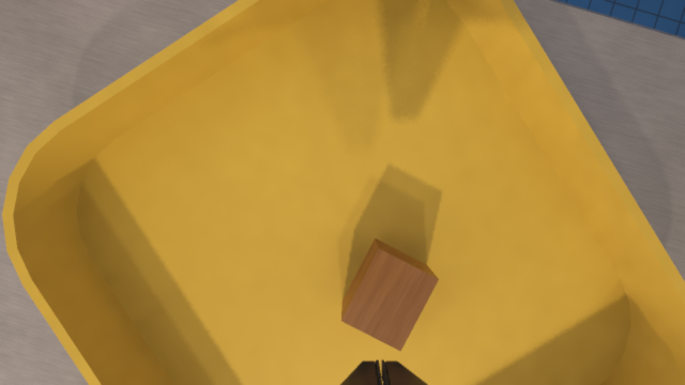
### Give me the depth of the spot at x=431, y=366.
Roughly 22.8cm

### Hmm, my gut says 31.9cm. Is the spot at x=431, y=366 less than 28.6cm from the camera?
Yes

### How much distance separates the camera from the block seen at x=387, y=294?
Roughly 19.6cm

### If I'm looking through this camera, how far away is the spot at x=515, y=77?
Roughly 20.3cm

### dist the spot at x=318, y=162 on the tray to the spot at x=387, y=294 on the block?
Roughly 7.5cm

